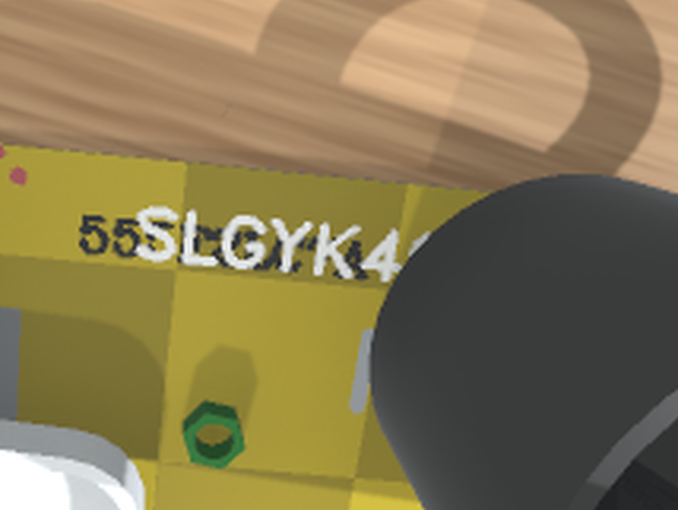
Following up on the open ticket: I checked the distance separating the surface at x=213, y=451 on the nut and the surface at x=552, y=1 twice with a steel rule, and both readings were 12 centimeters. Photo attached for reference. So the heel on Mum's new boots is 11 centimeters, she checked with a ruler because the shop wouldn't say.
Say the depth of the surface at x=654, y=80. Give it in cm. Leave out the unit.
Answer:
17.7
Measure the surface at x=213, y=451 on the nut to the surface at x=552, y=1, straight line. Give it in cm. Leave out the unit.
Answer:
12
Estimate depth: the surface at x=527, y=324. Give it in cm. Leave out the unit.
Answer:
12.5
